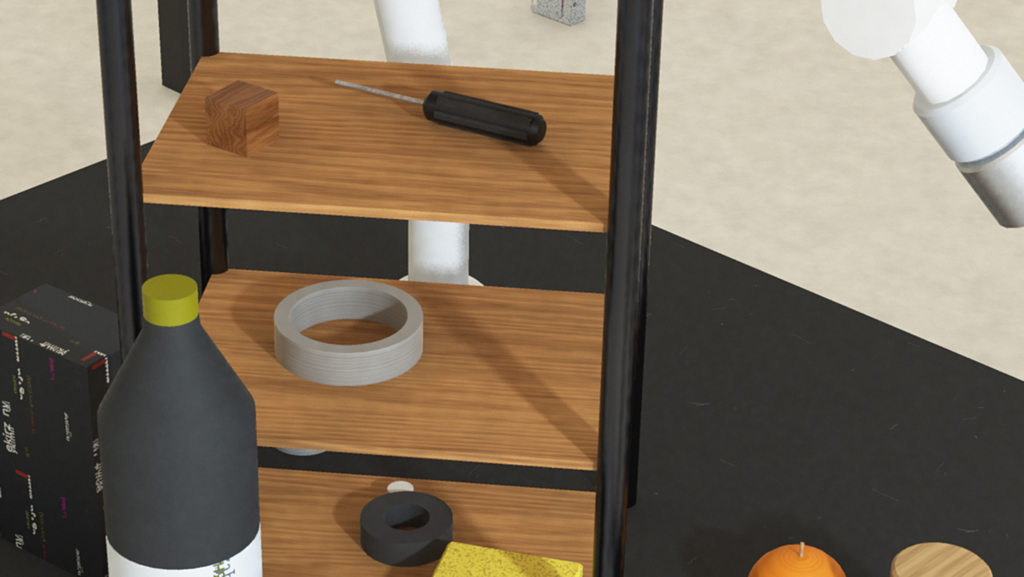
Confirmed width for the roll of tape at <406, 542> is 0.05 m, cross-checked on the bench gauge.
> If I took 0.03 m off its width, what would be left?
0.02 m
